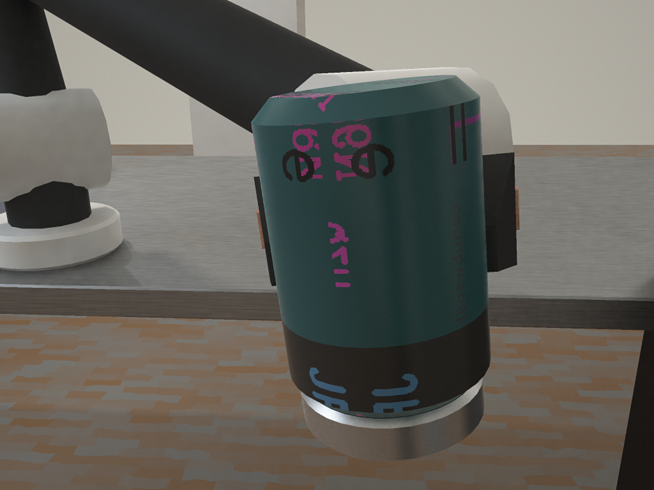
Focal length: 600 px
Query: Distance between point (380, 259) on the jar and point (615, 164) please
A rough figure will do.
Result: About 99 centimeters.
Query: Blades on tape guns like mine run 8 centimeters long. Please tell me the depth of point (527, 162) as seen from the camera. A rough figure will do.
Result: About 104 centimeters.
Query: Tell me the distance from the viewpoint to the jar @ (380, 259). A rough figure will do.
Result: About 15 centimeters.
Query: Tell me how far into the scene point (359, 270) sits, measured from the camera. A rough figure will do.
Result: About 16 centimeters.
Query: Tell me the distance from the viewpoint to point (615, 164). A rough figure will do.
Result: About 101 centimeters.
